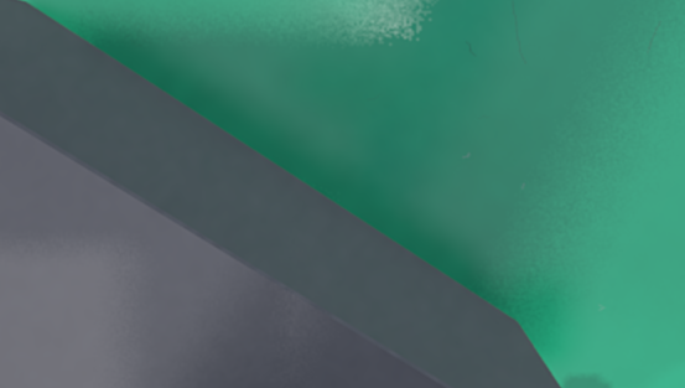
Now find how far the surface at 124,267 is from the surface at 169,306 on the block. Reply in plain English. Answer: The distance from the surface at 169,306 on the block to the surface at 124,267 is 6 mm.
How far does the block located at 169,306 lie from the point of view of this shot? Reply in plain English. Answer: In camera coordinates, the block located at 169,306 has a depth of 67 mm.
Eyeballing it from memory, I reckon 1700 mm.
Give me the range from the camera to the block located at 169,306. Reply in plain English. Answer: The range from the camera to the block located at 169,306 is 67 mm.
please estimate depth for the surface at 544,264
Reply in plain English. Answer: The distance between the lens and the surface at 544,264 is 125 mm.
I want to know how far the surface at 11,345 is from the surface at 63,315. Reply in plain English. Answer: In the real scene, the surface at 11,345 and the surface at 63,315 are separated by 7 mm, point to point.
